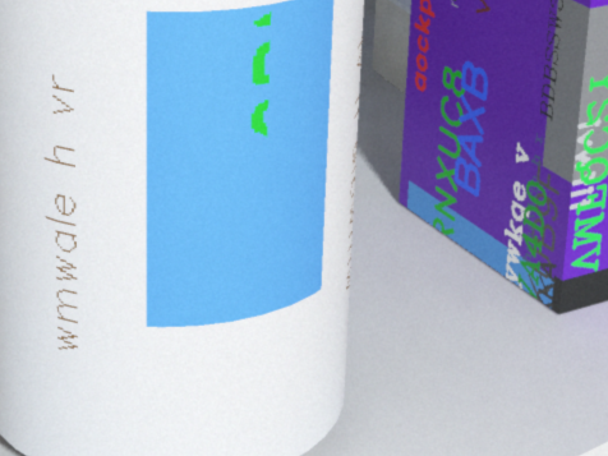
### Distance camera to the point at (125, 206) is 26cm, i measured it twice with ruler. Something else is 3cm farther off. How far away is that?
It works out to 29cm.

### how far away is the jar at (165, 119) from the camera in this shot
The depth is 25.4cm.

